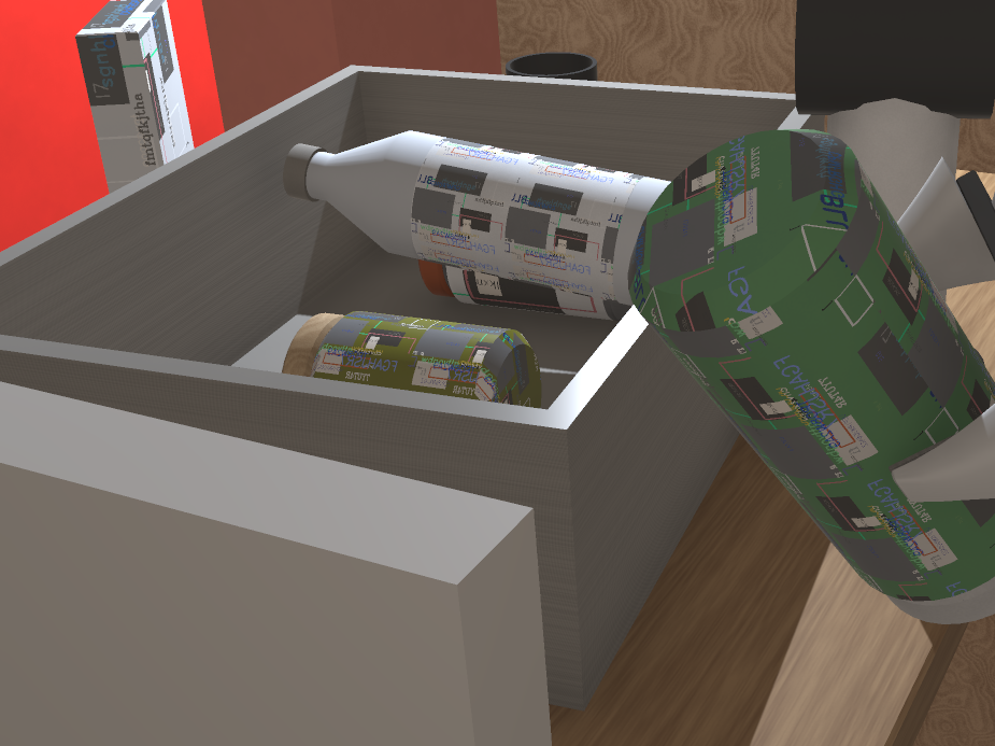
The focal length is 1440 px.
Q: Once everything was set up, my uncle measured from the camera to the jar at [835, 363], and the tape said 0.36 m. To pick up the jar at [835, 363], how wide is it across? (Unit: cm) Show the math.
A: Distance from the camera ≈ 36.0 cm (given)
Edges: (751, 445), (956, 319)
Size in the image = √((956 - 751)² + (445 - 319)²) = 241 px
Real size = distance from the camera · size in the image / focal length = 36.0 · 241 / 1440 = 6.0 cm
